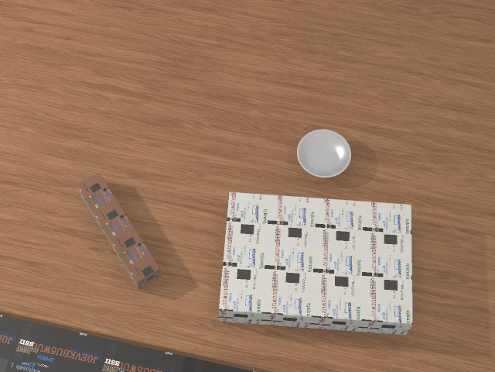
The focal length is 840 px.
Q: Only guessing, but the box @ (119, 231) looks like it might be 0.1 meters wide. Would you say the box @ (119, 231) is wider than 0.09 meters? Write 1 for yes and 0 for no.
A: 0
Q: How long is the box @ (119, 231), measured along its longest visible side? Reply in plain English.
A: It comes to about 0.21 meters.
